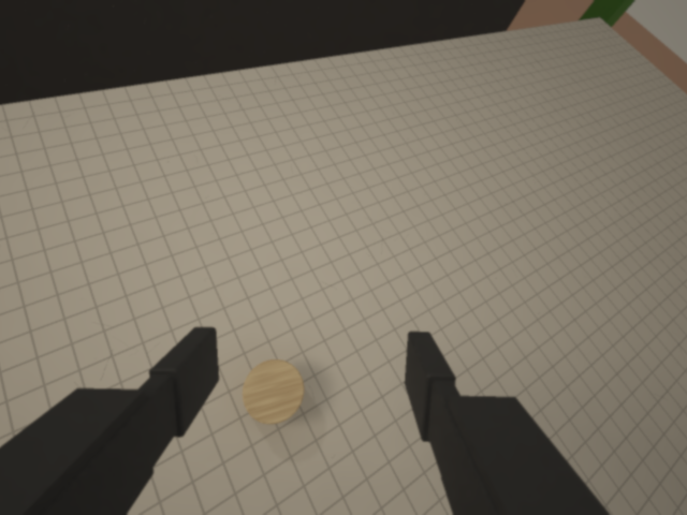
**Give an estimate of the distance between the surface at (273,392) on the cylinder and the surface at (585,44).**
approximately 799 mm

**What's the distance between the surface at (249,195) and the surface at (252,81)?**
approximately 159 mm

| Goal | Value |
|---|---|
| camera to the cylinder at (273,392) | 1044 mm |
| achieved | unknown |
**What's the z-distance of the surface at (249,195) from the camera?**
approximately 319 mm

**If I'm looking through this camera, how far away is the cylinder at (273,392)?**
approximately 225 mm

